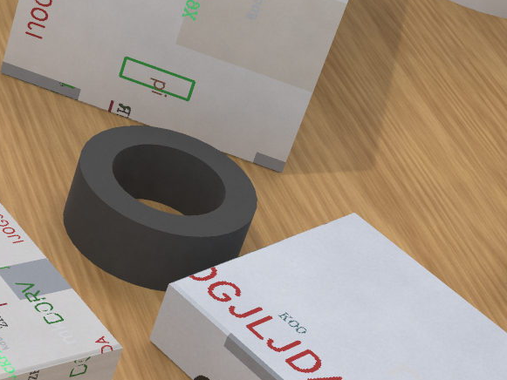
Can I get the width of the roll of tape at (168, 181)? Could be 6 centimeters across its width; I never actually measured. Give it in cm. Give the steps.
Depth ≈ 44.5 cm
Opposite edges: (73, 177), (244, 241)
Apparent size = √((244 − 73)² + (241 − 177)²) = 183 px
Focal length ≈ 1670 px
Actual size = depth × apparent size ÷ focal length = 44.5 × 183 ÷ 1670 = 4.9 cm
